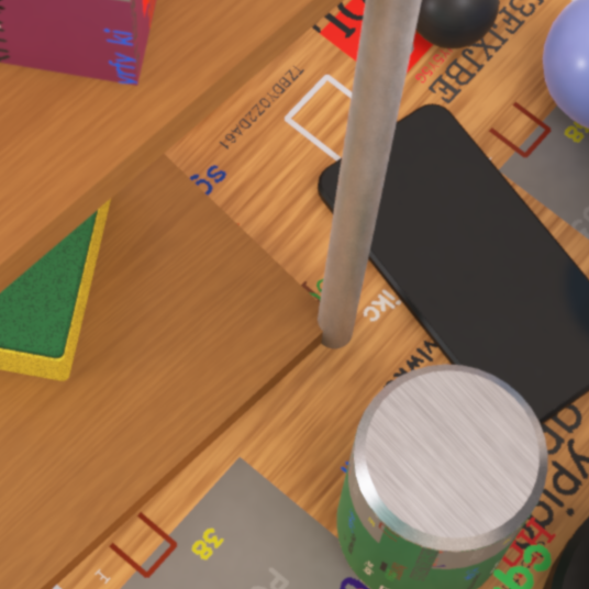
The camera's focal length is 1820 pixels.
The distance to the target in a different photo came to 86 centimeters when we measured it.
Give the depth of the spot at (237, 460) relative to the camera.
Roughly 79.5 centimeters.
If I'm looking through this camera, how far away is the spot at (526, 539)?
Roughly 78.7 centimeters.
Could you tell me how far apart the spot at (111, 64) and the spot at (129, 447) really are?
Roughly 32.4 centimeters.
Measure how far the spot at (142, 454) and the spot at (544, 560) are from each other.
Roughly 18 centimeters.
